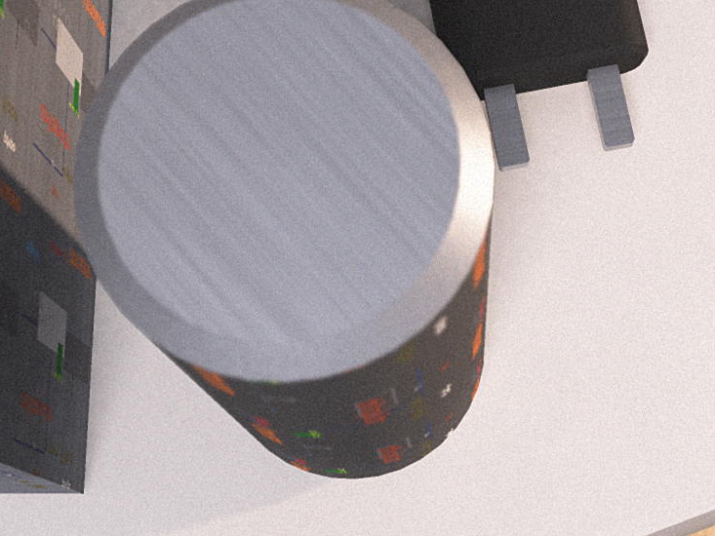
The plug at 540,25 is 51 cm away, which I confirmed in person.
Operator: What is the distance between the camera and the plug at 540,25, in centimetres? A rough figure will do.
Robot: 51 cm
